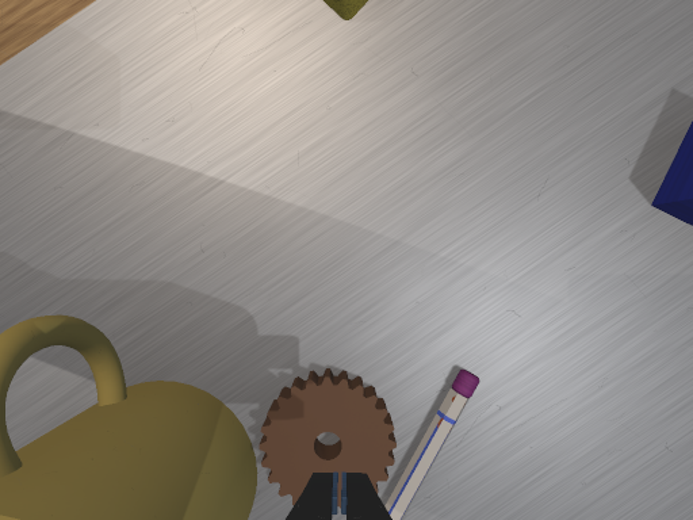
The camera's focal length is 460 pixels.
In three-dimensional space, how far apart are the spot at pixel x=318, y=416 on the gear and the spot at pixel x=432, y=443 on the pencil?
It's about 4.9 cm.
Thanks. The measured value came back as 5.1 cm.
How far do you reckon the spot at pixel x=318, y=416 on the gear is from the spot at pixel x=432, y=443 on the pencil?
The stated value is 5.1 cm.
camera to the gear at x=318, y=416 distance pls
It's 19.1 cm away.
